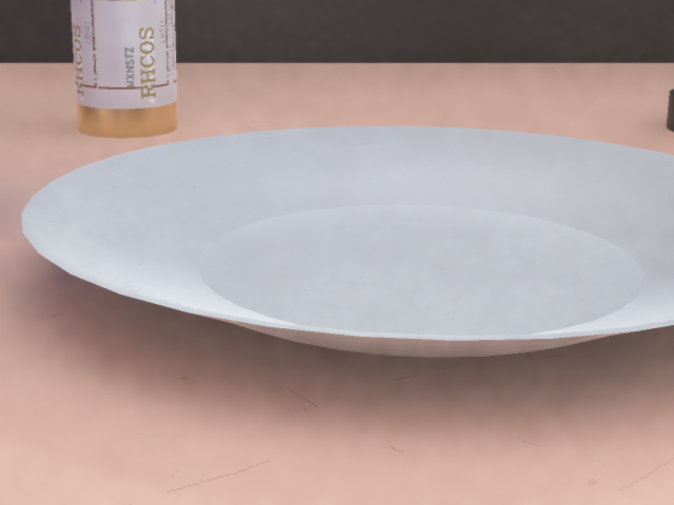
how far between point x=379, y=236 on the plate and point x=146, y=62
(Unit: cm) 22.4 cm
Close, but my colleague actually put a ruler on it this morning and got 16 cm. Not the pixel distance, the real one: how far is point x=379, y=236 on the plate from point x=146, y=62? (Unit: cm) 16 cm
